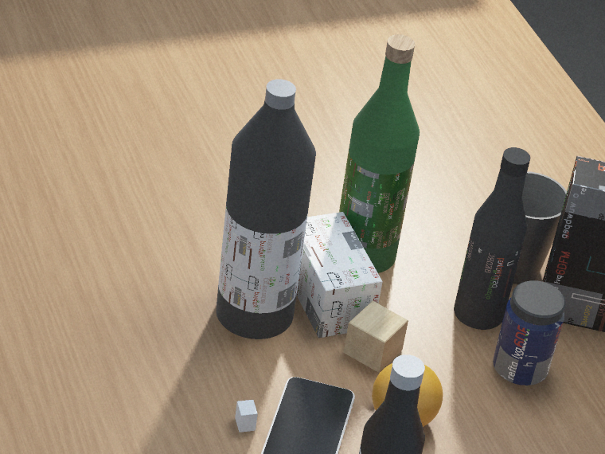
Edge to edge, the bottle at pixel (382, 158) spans 7 centimetres.
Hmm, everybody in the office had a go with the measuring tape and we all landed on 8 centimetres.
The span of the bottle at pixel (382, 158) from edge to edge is 8 centimetres.
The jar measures 7 centimetres across.
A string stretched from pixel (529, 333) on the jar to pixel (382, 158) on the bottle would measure 28 centimetres.
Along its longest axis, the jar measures 13 centimetres.
